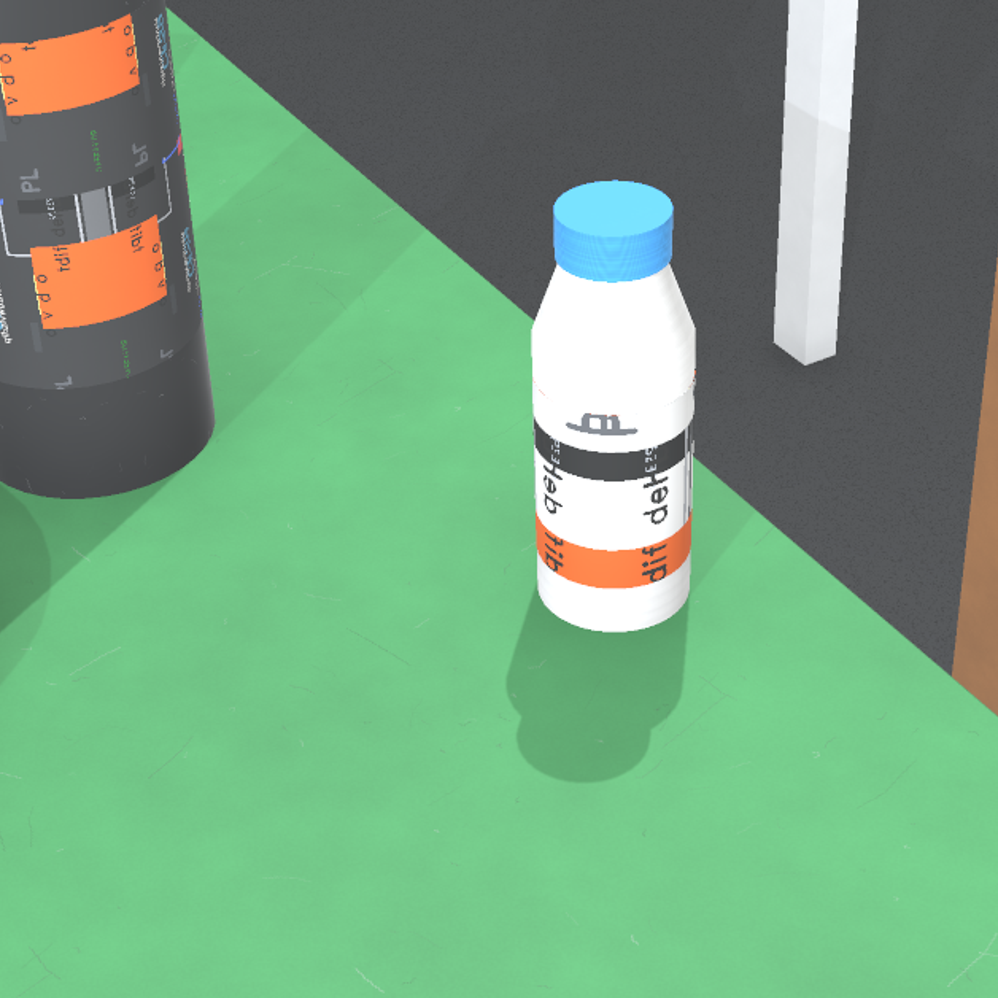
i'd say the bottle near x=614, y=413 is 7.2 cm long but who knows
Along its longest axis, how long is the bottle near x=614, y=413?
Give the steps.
Depth: about 57.0 cm
Opposite edges: (613, 181), (613, 631)
Size in the image = 631 - 181 = 450 px
Focal length: about 2150 px
Physical size = depth * size in the image / focal length = 57.0 * 450 / 2150 = 11.9 cm
